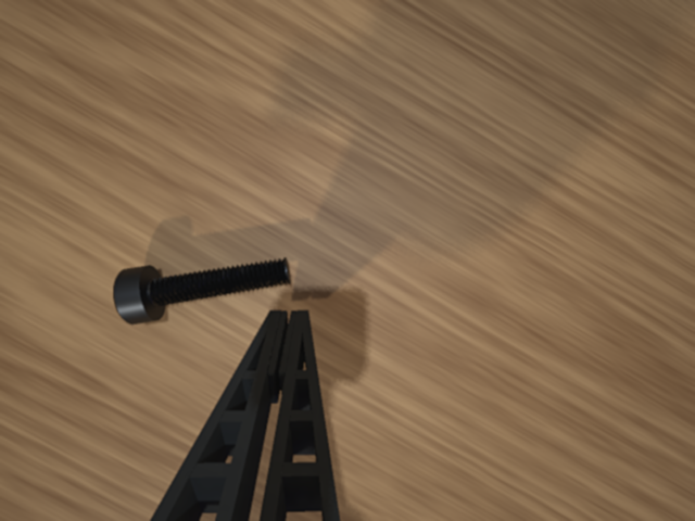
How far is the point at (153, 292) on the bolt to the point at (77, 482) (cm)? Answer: 7.4
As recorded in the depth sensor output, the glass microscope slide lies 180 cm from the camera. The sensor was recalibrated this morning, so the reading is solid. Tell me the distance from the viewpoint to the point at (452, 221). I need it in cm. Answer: 14.1
